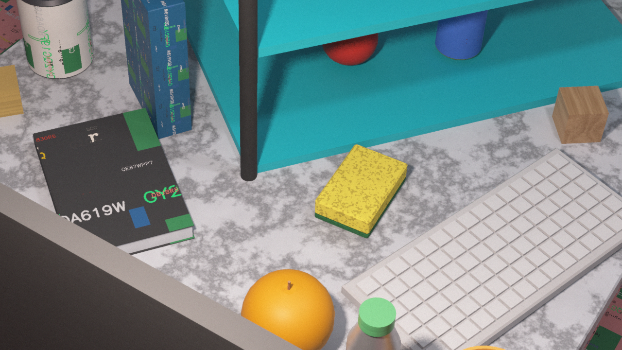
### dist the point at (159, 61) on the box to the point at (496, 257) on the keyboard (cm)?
38.6 cm

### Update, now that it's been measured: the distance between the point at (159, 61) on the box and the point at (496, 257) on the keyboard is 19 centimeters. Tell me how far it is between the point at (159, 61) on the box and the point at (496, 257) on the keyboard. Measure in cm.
19 cm

